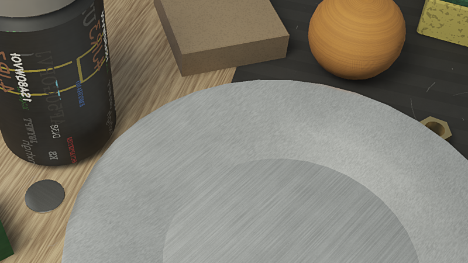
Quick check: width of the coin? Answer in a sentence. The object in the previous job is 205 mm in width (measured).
The coin has a width of 24 mm.
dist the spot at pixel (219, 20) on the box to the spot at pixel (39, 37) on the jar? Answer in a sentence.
Measured point to point, the spot at pixel (219, 20) on the box and the spot at pixel (39, 37) on the jar are 177 mm apart.
